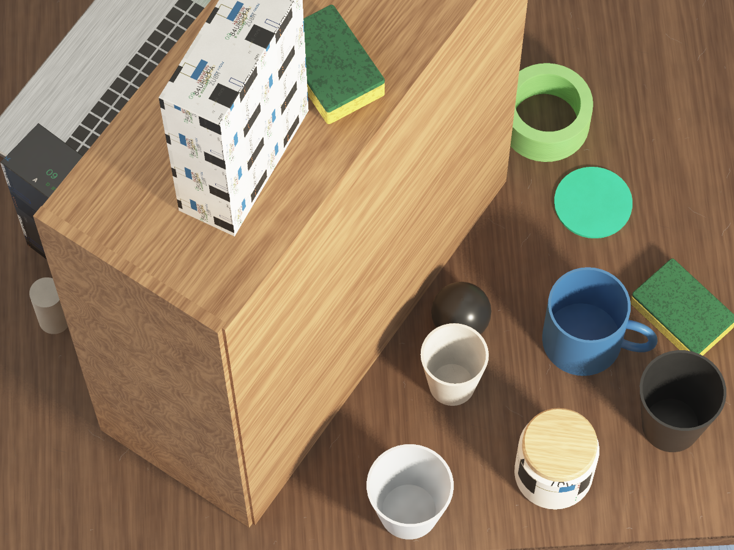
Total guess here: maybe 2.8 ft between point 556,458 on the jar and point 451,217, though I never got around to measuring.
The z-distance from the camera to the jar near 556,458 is 7.8 ft.
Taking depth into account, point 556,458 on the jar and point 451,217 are 1 ft apart.
